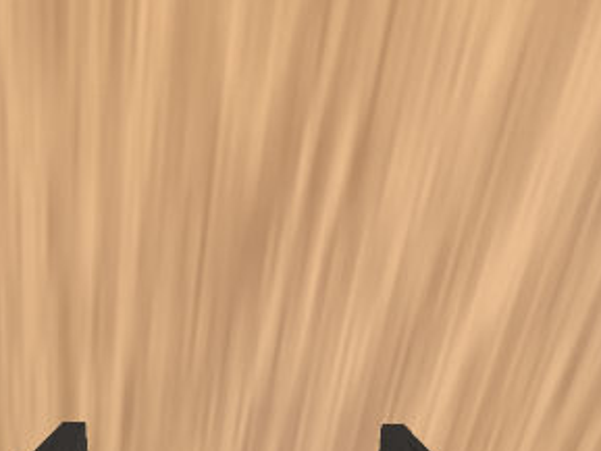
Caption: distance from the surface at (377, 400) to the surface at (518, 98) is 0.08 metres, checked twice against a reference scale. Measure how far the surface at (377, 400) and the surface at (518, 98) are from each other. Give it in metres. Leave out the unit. 0.08
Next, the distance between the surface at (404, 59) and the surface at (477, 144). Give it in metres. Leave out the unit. 0.025
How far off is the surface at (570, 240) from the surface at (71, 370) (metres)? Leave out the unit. 0.125
